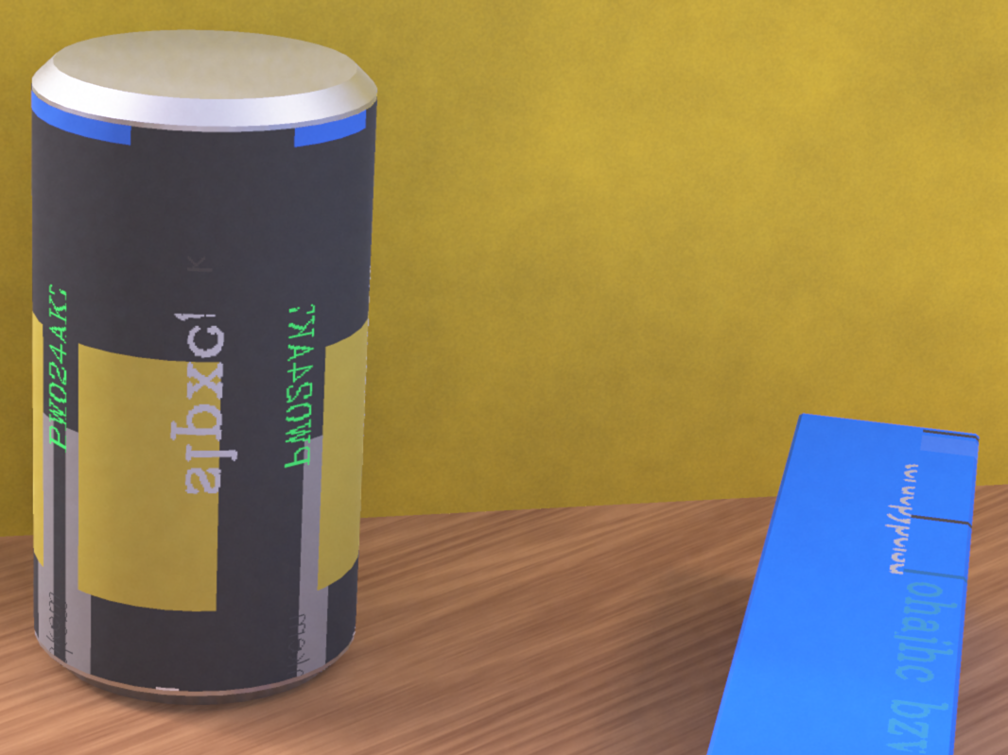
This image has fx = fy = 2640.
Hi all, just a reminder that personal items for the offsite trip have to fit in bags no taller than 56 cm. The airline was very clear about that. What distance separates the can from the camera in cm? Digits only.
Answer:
49
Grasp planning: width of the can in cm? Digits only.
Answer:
6
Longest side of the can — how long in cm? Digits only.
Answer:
13
